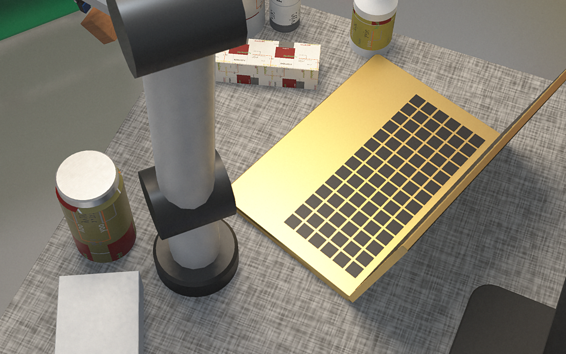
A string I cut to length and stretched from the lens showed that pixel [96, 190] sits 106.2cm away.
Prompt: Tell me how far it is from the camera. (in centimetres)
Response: 106.2cm

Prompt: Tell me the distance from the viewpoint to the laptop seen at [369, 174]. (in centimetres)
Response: 125.6cm

